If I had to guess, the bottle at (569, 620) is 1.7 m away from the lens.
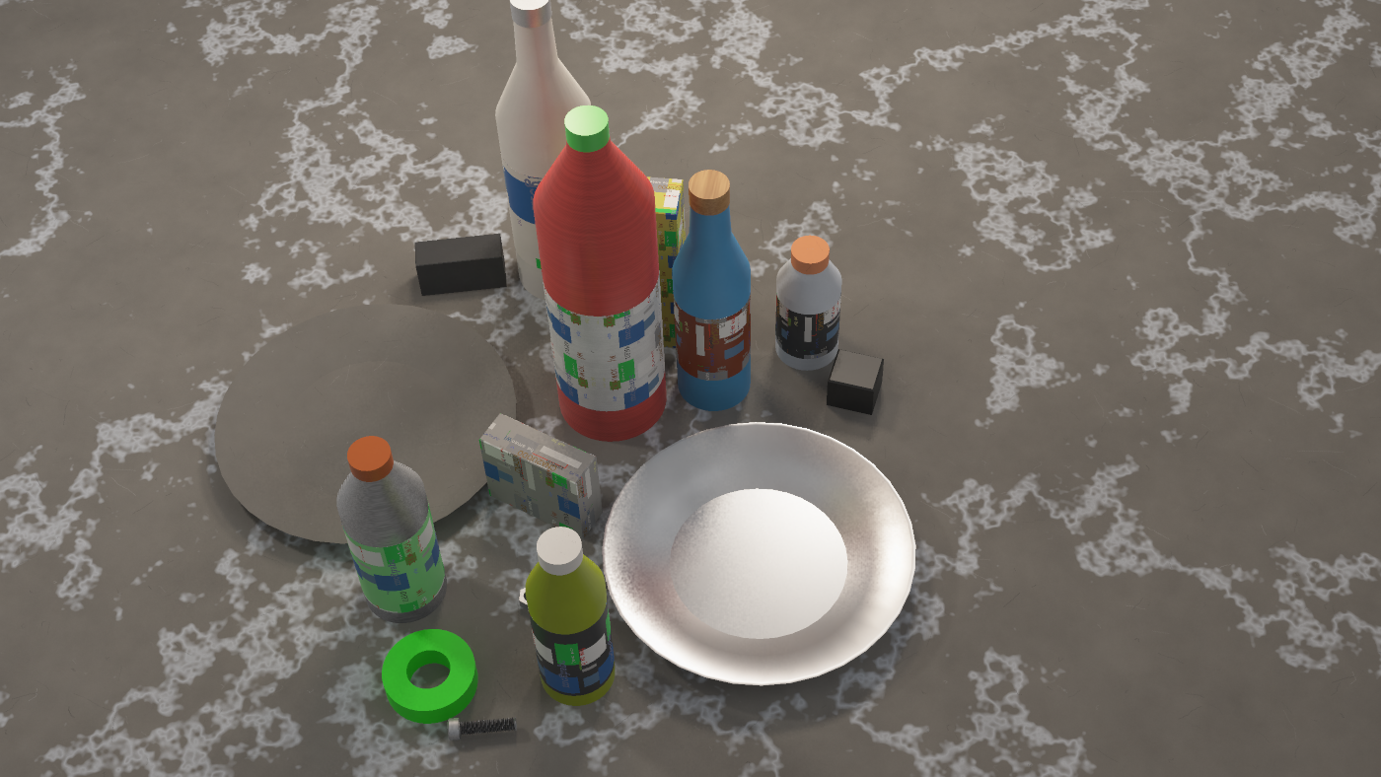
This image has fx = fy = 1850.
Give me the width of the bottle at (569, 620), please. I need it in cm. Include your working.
Distance ≈ 125.9 cm
Opposite edges: (531, 622), (608, 609)
Apparent span = √((608 - 531)² + (622 - 609)²) = 78 px
Real span = distance · apparent span / focal length = 125.9 · 78 / 1850 = 5.3 cm
